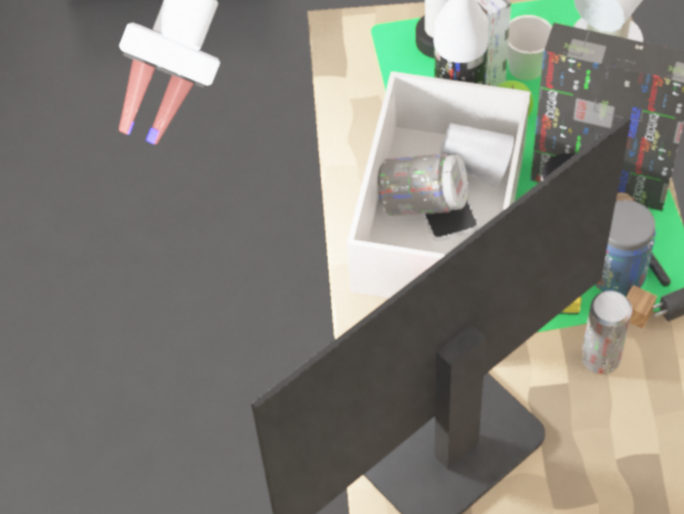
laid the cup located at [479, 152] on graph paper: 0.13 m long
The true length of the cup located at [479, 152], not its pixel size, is 0.13 m.
